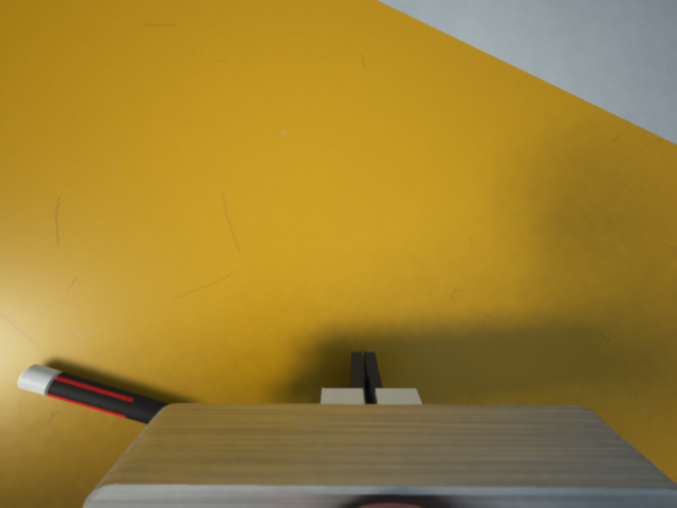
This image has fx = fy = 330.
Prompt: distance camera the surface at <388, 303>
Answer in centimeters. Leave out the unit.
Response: 15.9

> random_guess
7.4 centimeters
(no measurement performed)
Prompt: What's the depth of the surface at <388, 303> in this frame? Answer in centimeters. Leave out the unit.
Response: 15.9

